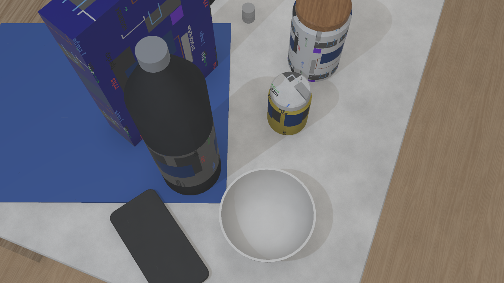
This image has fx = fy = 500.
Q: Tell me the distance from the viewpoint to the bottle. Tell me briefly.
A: 20 in, roughly.
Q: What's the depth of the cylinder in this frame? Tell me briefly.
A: 32.4 in, roughly.
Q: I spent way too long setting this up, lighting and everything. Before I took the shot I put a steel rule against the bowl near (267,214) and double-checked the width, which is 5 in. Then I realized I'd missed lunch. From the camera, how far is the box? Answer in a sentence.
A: The depth is 21.7 in.
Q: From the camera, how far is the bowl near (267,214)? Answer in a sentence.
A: That's 28 in.
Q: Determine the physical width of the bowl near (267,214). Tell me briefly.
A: 5 in, going by the figure you gave.
